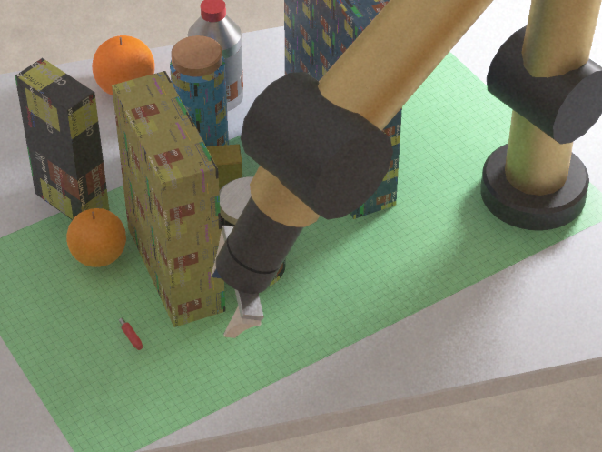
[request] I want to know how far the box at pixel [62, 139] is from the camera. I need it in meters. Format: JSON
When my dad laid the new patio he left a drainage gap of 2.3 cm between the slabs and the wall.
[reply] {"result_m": 1.73}
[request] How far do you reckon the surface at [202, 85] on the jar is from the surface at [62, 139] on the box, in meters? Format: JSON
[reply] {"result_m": 0.17}
